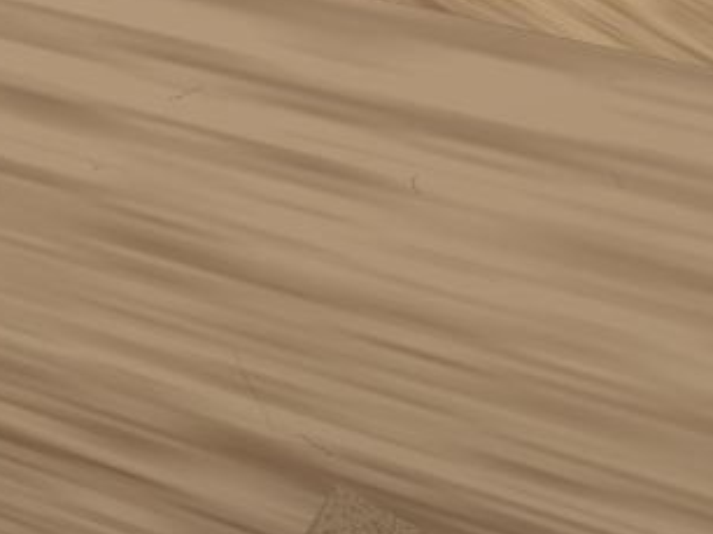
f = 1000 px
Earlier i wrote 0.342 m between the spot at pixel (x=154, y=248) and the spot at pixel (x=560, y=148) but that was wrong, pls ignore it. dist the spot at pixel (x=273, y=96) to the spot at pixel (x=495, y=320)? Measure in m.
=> 0.058 m
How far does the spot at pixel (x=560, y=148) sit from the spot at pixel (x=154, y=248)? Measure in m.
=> 0.08 m
